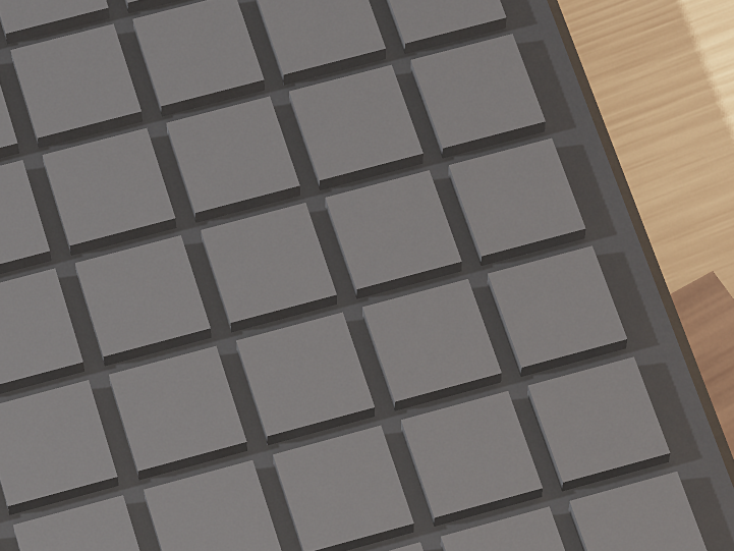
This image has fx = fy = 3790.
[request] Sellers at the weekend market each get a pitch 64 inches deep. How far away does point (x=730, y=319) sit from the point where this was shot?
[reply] approx. 22.3 inches
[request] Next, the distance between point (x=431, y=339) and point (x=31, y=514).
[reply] approx. 2.5 inches
